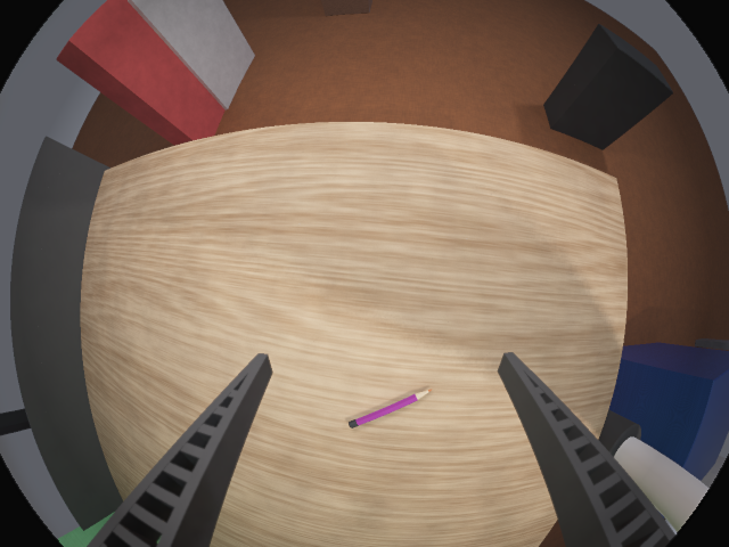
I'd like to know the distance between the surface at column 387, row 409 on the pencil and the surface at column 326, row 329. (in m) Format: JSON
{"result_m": 0.093}
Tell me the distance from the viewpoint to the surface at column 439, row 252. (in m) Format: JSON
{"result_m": 0.221}
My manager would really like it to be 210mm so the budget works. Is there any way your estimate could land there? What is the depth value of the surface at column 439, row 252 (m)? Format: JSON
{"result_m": 0.221}
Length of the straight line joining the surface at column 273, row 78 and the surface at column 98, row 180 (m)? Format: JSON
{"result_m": 1.18}
